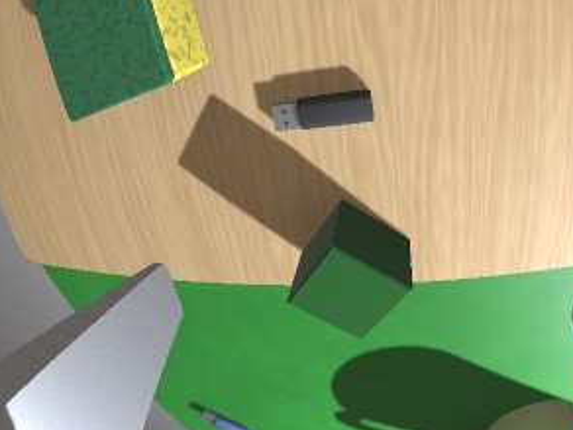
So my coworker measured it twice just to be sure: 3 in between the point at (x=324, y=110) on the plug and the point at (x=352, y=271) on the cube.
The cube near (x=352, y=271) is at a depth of 8 in.
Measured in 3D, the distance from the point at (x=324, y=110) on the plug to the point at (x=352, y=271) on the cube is 3 in.
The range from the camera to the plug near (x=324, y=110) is 7 in.
